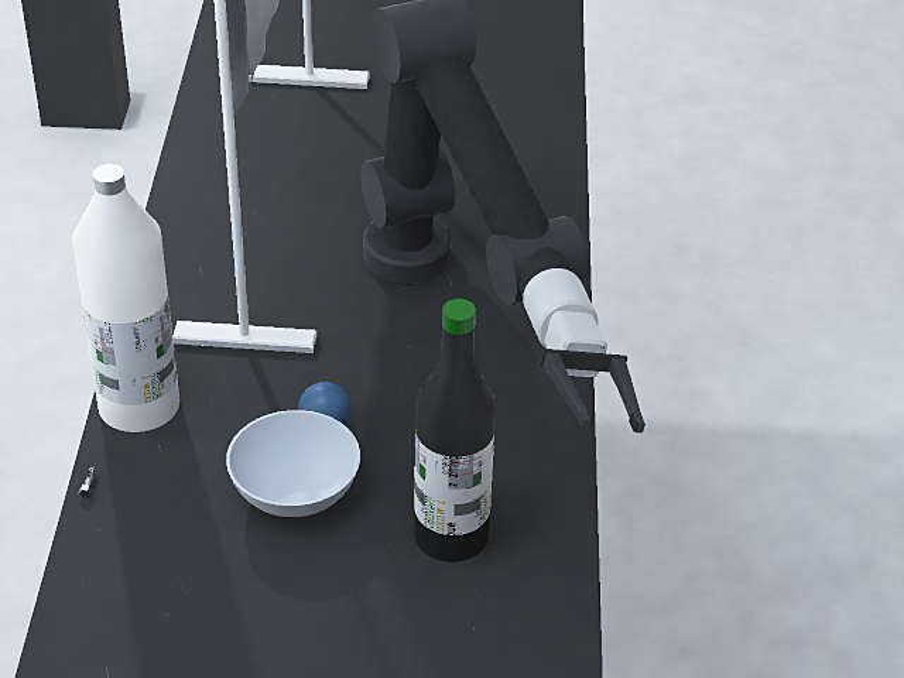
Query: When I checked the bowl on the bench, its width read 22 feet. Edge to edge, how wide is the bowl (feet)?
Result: About 0.4 feet, going by the photo. Is 22 feet a typo?
